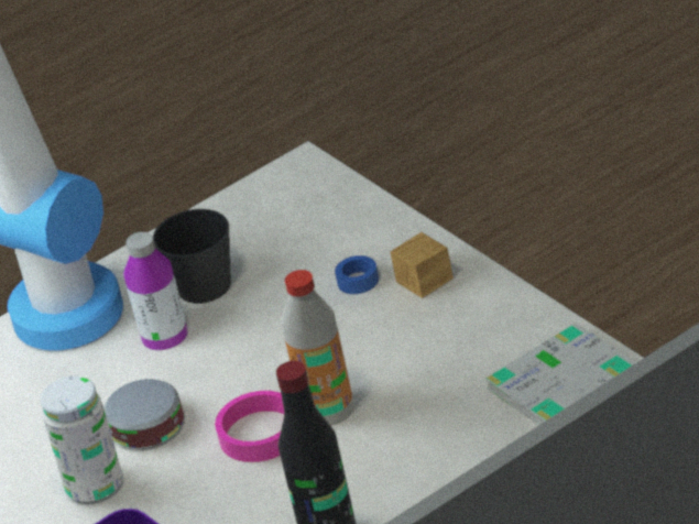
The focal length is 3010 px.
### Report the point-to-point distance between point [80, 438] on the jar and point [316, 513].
~0.28 m

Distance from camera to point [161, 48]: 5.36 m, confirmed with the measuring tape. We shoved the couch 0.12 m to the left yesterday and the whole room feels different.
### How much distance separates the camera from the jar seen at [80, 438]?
~3.15 m

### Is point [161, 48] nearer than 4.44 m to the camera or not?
no

